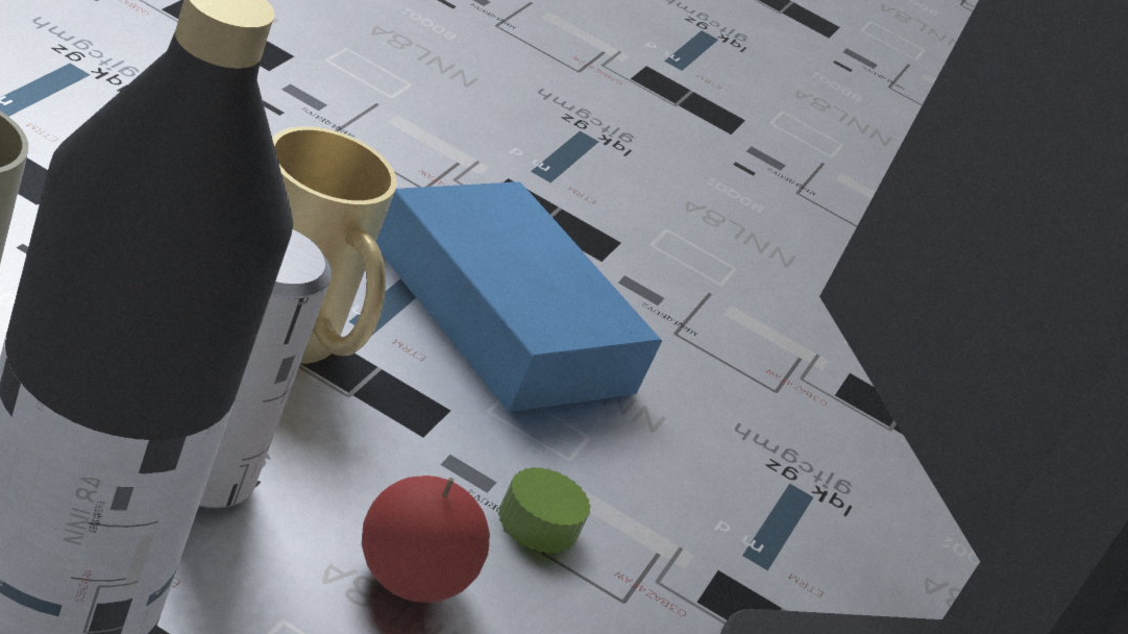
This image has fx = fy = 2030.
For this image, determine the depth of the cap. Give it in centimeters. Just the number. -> 101
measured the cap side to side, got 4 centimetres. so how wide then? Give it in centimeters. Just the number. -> 4
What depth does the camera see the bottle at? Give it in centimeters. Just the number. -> 70
